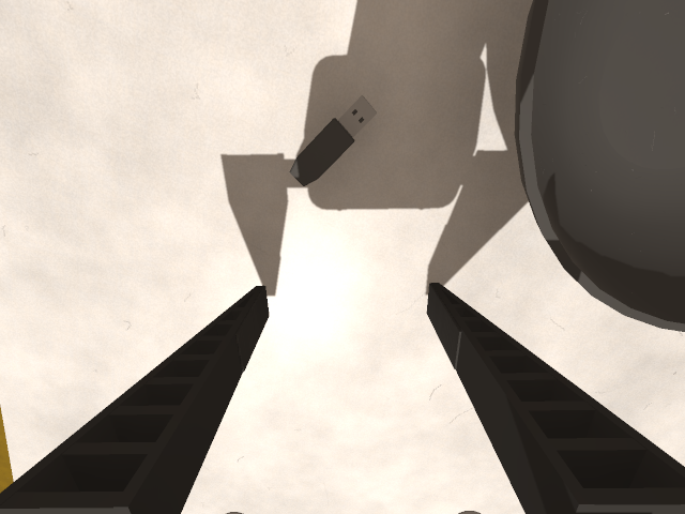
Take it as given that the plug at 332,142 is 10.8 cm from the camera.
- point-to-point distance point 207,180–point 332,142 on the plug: 5.8 cm
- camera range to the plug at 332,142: 10.8 cm
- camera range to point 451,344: 10.7 cm
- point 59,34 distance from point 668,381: 32.7 cm
